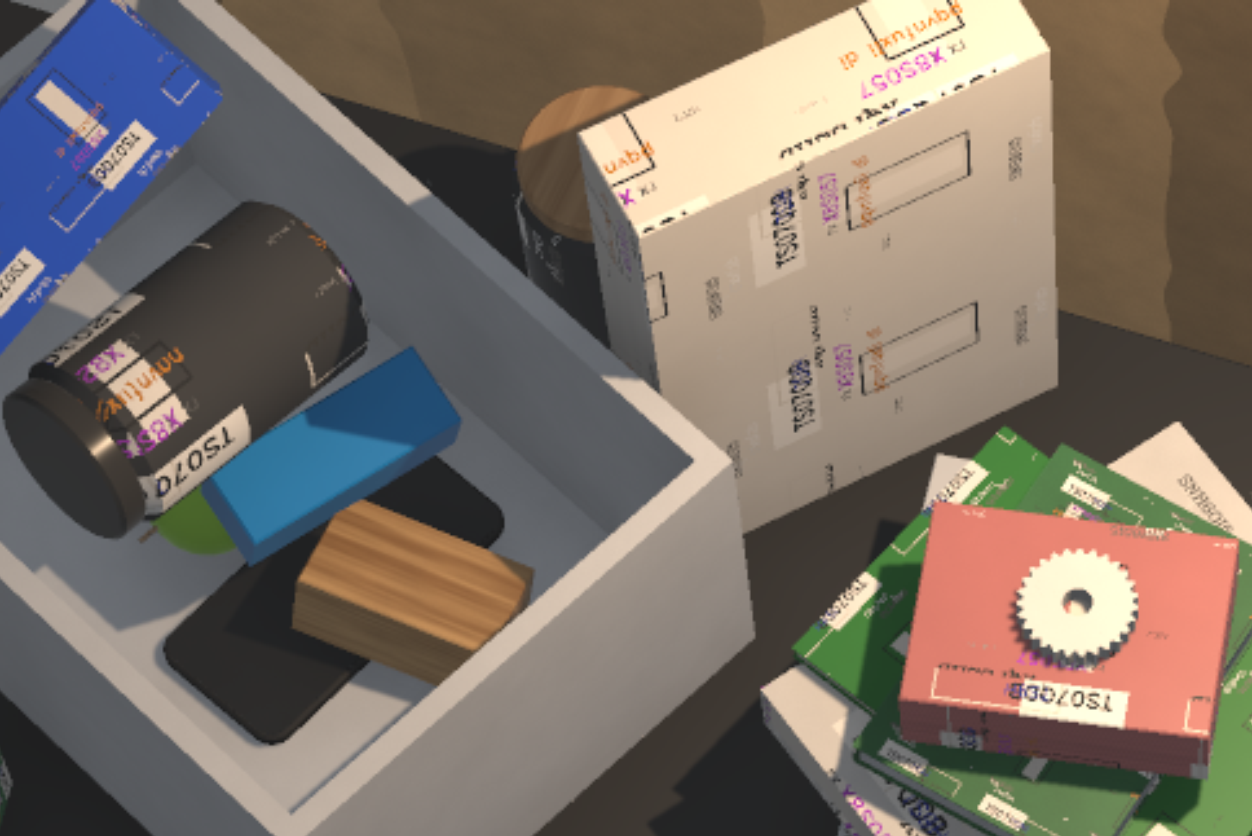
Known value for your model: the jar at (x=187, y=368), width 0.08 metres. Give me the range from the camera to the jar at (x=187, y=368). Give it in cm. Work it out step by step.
True size = 8.0 cm (from the question)
Endpoints: (128, 294), (247, 447)
Size in pixels = √((247 − 128)² + (447 − 294)²) = 194 px
Focal length ≈ 6210 px
Distance = focal length × true size ÷ size in pixels = 6210 × 8.0 ÷ 194 = 256.1 cm
